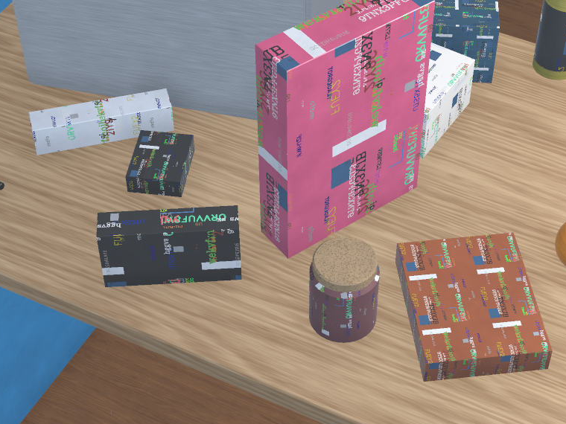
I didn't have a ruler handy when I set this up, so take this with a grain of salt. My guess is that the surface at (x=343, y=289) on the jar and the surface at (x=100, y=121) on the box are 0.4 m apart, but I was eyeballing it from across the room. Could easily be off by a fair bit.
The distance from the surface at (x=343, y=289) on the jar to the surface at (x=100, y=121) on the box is 0.5 m.
